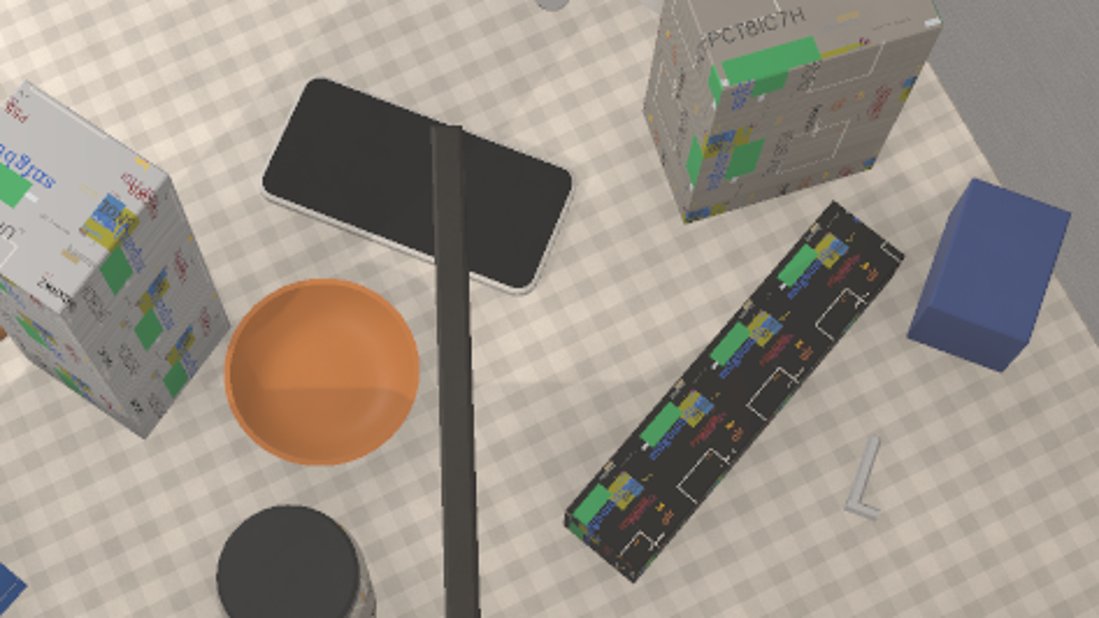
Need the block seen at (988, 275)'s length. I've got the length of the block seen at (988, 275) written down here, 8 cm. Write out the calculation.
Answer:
Physical span: about 8.0 cm (from the question)
So the length is 8.0 cm.
